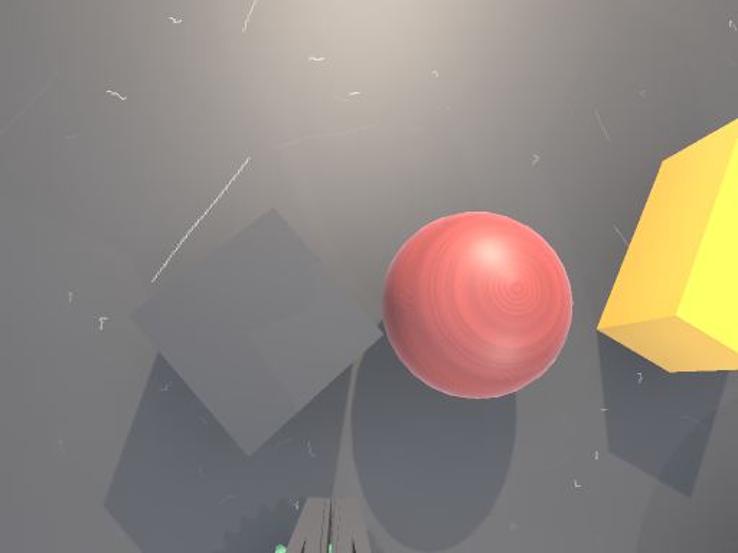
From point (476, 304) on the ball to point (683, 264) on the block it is 8.6 cm.
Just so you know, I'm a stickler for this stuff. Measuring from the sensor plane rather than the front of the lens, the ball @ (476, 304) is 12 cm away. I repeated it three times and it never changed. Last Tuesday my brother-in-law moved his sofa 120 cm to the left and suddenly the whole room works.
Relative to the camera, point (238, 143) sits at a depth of 17 cm.
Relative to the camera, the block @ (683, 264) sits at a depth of 15.5 cm.
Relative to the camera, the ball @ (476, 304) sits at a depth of 12 cm.
